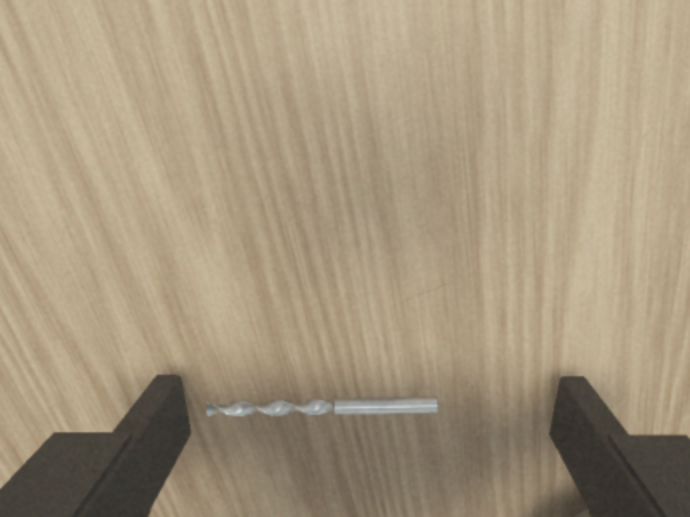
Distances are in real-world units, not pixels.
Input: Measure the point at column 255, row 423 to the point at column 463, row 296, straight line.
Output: My estimate is 0.074m.
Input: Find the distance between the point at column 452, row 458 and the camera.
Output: Estimated at 0.134m.
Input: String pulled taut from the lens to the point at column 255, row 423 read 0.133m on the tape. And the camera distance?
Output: That's 0.133m.
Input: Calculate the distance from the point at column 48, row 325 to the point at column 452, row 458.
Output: It comes to 0.124m.
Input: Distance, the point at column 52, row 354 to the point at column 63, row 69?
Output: Straight line: 0.077m.
